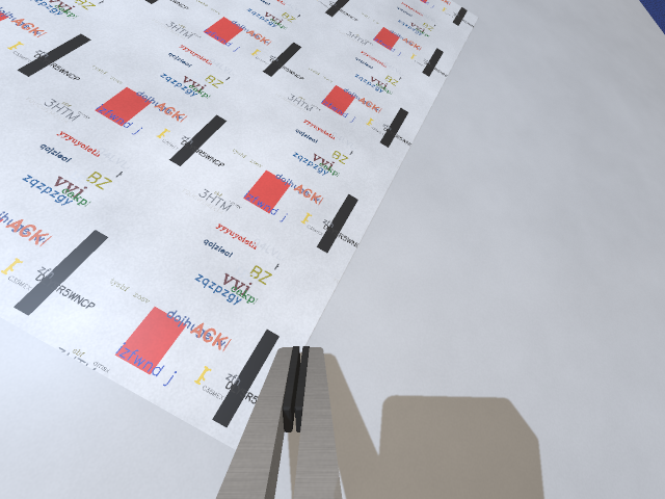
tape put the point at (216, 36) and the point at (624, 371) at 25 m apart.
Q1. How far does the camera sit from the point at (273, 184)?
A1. I'd say 12.8 cm.

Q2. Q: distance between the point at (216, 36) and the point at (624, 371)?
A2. About 24.7 cm, going by the photo. Is 25 m a typo?

